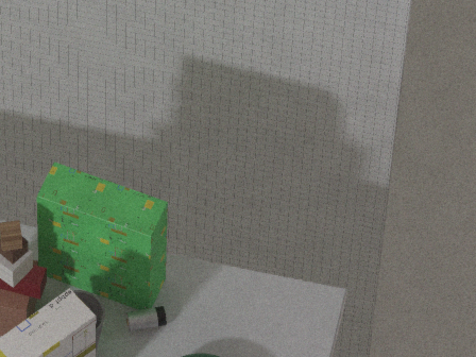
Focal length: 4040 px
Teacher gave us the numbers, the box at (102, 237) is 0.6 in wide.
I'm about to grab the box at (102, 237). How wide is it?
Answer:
That 0.6 in doesn't fit this picture. I'd estimate 0.6 ft.
